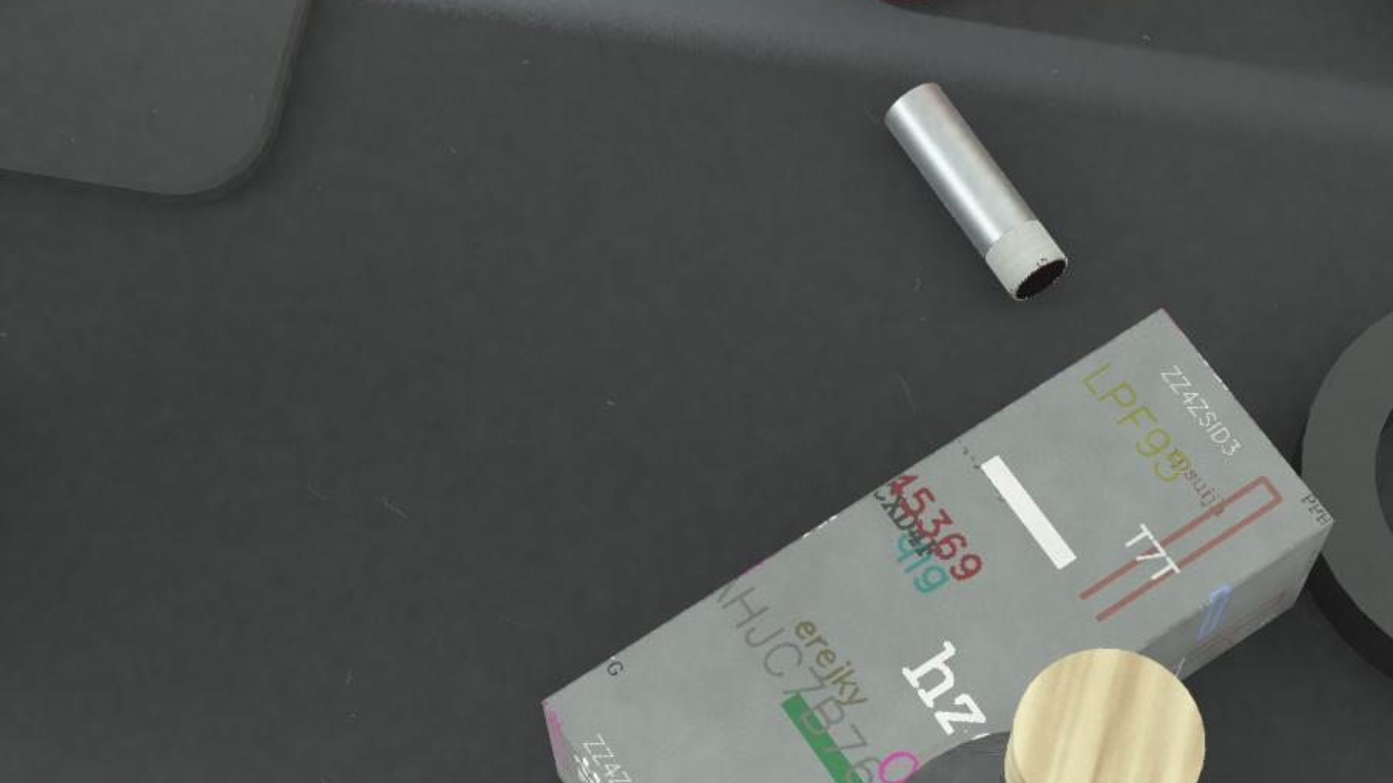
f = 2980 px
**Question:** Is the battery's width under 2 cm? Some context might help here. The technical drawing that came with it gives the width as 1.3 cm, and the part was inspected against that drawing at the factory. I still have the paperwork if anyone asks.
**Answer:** Yes

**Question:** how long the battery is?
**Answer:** 4.8 cm

